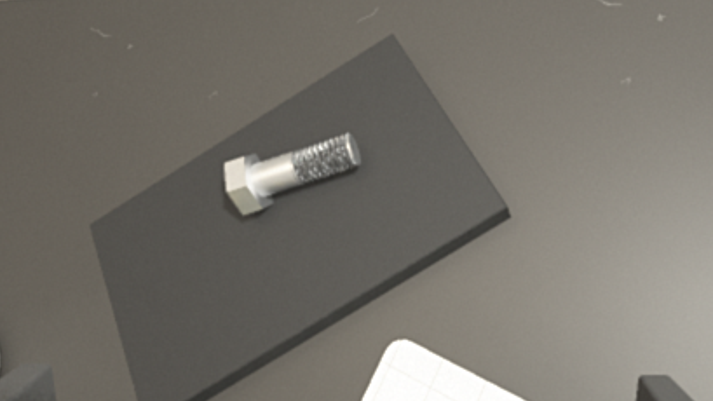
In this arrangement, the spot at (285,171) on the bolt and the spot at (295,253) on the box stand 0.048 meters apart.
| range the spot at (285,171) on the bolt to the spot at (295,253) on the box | 0.048 meters. |
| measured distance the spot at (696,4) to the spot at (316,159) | 0.242 meters. |
